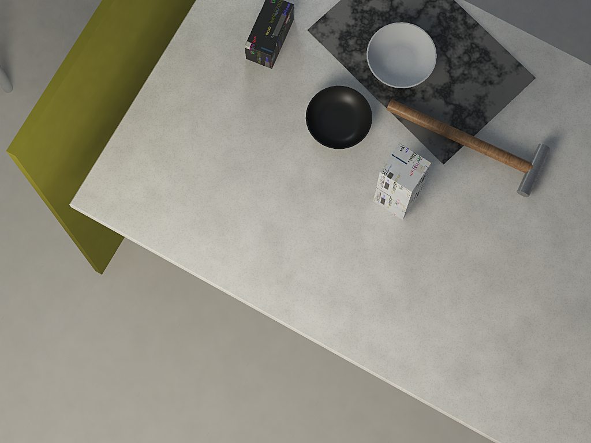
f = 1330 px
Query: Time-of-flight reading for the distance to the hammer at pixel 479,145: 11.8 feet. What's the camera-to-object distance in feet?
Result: 11.8 feet
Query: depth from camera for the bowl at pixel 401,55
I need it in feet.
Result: ~12.1 feet
